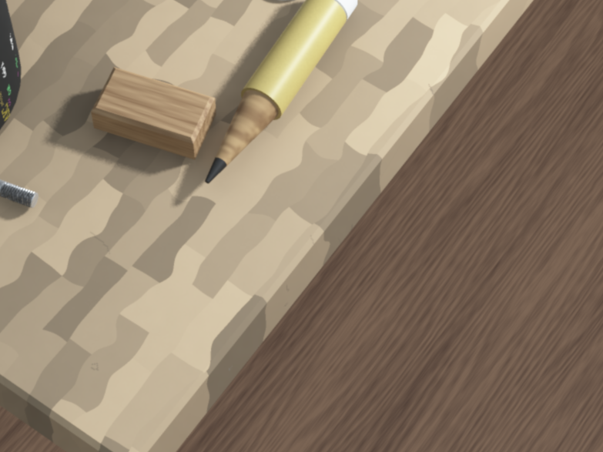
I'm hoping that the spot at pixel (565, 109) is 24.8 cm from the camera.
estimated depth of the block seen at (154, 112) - 63.4 cm
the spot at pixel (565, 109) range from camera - 148.6 cm
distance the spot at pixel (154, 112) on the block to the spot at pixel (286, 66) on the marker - 5.2 cm
